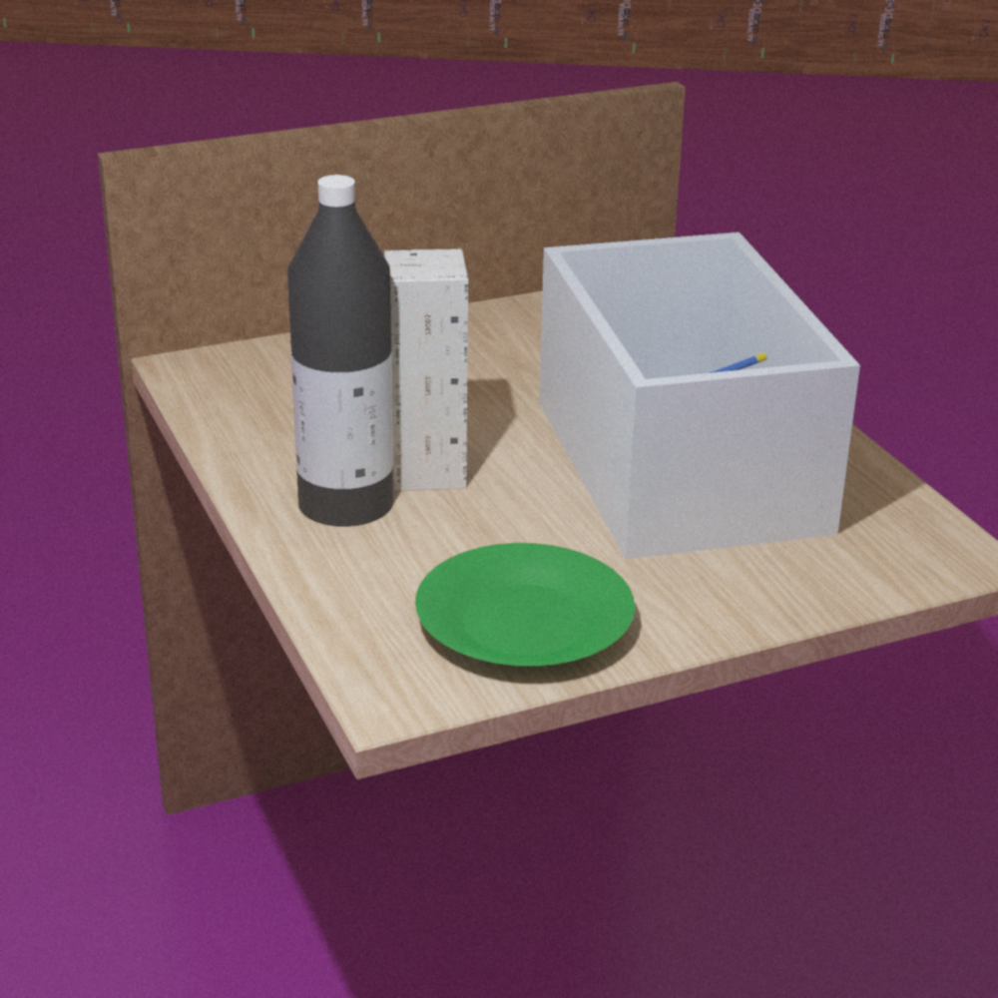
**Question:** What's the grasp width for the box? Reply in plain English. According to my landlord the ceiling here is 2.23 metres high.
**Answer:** 0.07 metres wide.

